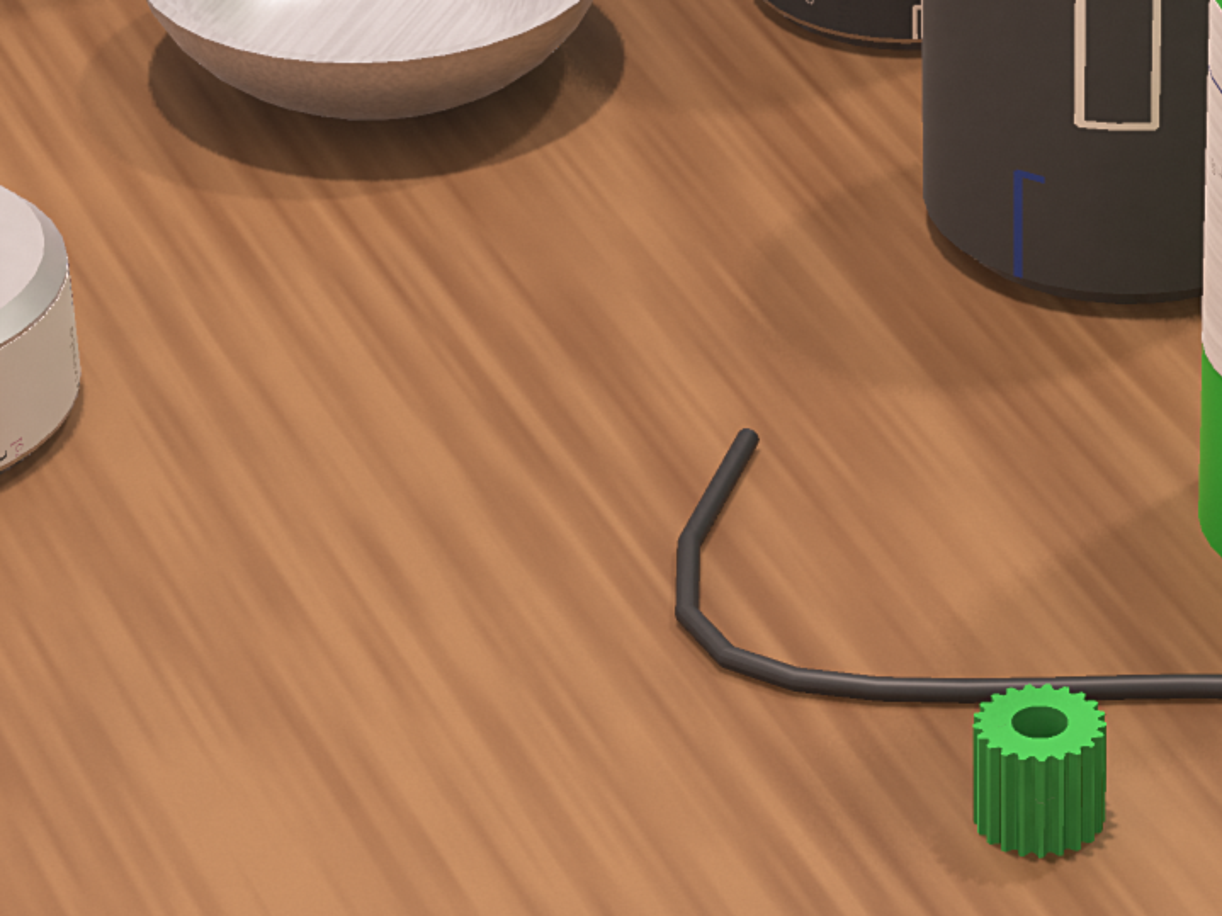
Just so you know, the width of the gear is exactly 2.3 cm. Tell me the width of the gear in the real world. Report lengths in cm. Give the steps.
Actual span = 2.3 cm (given)
Answer: 2.3 cm
